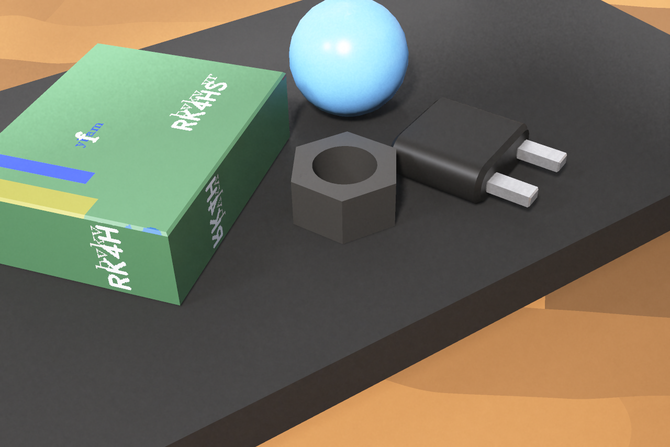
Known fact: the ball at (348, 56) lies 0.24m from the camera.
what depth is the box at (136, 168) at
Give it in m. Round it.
about 0.21m
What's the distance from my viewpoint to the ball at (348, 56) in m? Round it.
0.24m
